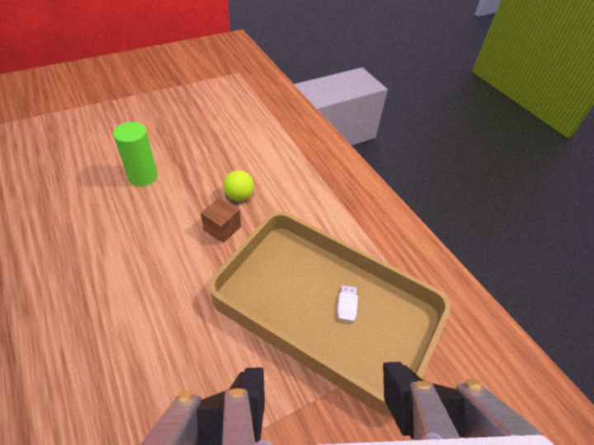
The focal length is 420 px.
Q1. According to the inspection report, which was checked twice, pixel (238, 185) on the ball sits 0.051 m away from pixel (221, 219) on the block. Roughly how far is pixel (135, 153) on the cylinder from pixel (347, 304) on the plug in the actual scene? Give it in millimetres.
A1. 276 millimeters

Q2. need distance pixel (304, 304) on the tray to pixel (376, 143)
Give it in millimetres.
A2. 1740 millimeters

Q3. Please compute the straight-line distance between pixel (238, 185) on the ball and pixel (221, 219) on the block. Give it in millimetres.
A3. 51 millimeters

